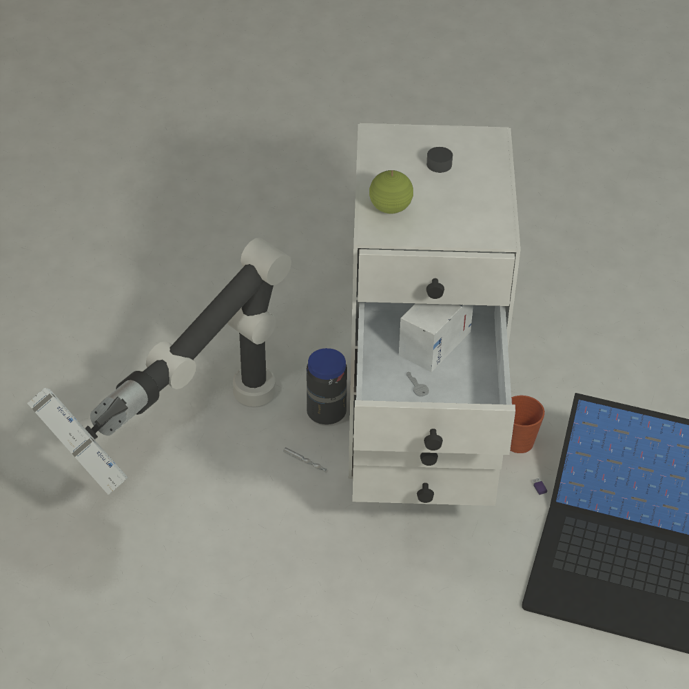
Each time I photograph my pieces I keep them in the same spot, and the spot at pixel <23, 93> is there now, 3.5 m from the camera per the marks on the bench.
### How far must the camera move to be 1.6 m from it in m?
1.9 m

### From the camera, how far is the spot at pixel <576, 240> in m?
Around 3.16 m

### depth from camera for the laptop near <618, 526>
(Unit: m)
Around 2.62 m

